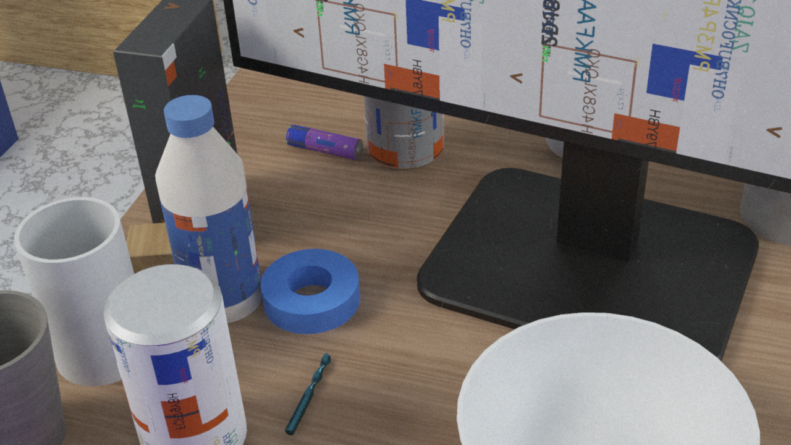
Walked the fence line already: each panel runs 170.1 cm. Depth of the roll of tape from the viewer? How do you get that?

Actual span ≈ 6.9 cm
Edge pixels: (262, 295), (359, 287)
Span in pixels = √((359 - 262)² + (295 - 287)²) = 97 px
Focal length ≈ 1070 px
Depth = focal length × actual span / span in pixels = 1070 × 6.9 / 97 = 76.1 cm
